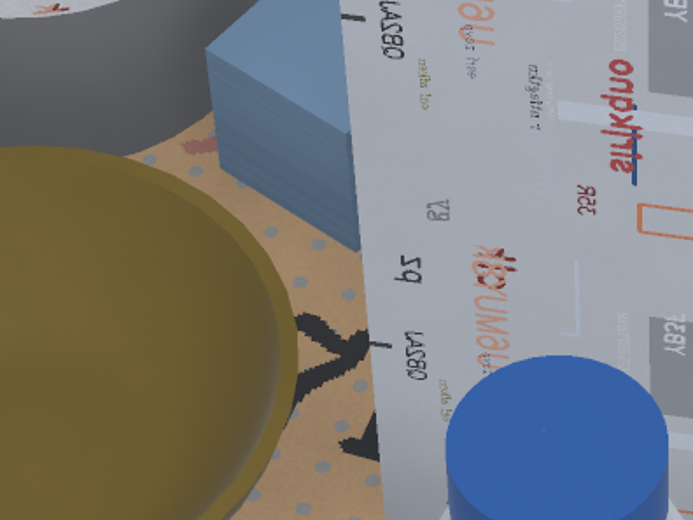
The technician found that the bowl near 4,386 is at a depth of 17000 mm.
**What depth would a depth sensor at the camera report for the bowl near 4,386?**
That 17000 mm doesn't fit this picture. I'd estimate 694 mm.

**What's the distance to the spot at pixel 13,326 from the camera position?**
700 mm

